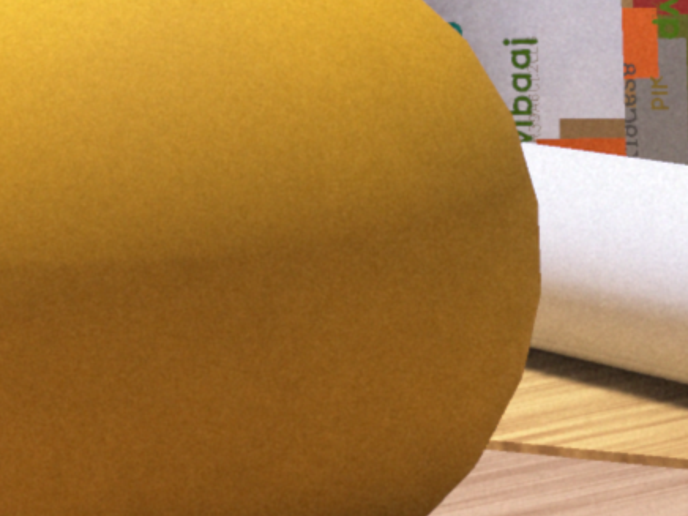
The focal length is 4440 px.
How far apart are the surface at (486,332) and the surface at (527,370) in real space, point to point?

15.1 centimetres

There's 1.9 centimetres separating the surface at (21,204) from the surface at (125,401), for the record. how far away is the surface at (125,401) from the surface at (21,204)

1.9 centimetres

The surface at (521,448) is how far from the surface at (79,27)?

11.8 centimetres

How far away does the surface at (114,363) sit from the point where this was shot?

37.6 centimetres

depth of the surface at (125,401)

37.7 centimetres

